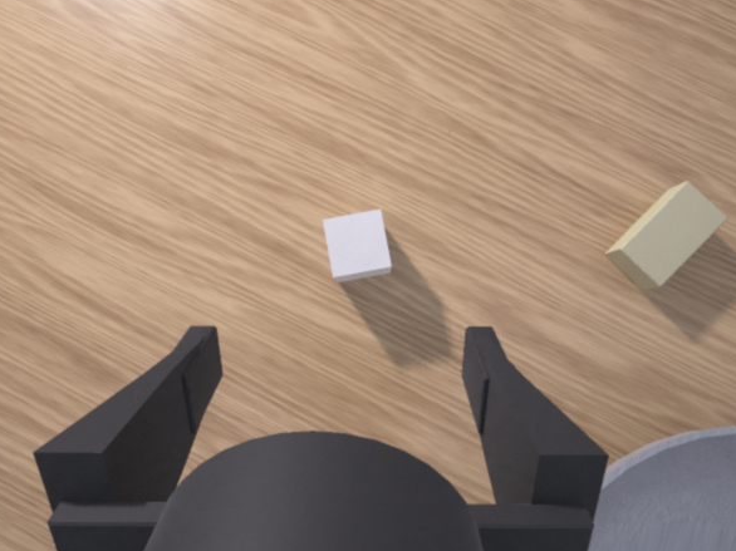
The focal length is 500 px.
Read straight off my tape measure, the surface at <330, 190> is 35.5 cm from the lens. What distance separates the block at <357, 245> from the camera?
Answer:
Approx. 31.3 cm.
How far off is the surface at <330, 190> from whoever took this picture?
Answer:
35.5 cm.
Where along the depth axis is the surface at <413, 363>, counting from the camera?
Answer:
Approx. 34.2 cm.
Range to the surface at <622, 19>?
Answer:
Approx. 36.2 cm.
